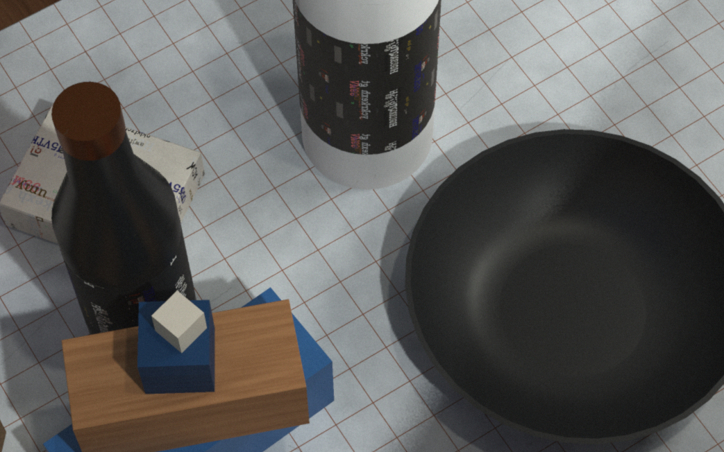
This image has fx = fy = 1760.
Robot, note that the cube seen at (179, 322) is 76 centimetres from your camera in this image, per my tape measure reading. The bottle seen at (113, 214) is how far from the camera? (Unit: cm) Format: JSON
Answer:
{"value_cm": 76.6}
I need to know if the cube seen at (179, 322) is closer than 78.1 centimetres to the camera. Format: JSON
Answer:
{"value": true}
